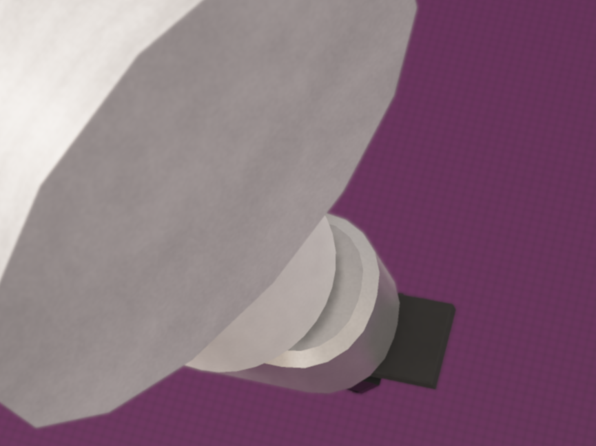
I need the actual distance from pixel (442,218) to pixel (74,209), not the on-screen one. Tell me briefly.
About 56 in, straight-line.

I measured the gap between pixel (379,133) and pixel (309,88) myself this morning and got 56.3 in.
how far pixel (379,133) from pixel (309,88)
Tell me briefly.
56.3 in, as you mentioned.

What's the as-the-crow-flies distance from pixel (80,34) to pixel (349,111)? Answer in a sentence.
It comes to 3.1 in.

